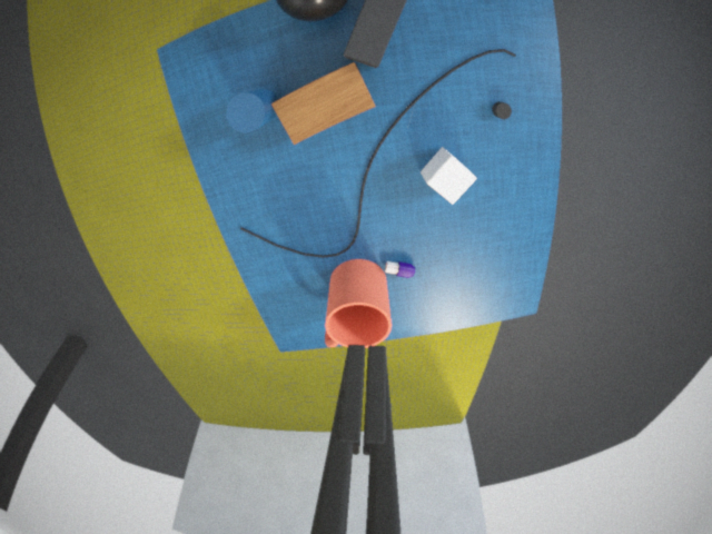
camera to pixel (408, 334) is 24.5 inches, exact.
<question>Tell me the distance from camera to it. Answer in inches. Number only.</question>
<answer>24.5</answer>
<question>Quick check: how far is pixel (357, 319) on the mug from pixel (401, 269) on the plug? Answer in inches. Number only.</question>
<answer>4.5</answer>
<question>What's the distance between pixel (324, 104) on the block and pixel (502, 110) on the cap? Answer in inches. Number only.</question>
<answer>9.4</answer>
